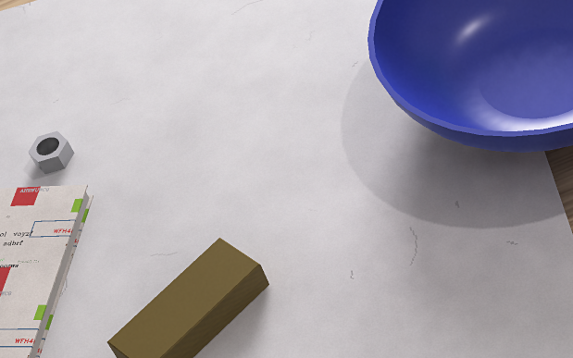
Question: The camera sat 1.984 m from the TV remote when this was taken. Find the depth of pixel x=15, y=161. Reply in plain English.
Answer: Looks like 0.752 m.

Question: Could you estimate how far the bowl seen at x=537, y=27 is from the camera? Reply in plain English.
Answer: The bowl seen at x=537, y=27 sits about 0.708 m away.

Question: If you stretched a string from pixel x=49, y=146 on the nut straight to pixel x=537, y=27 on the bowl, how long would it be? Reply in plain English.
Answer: Roughly 0.263 m in a straight line.

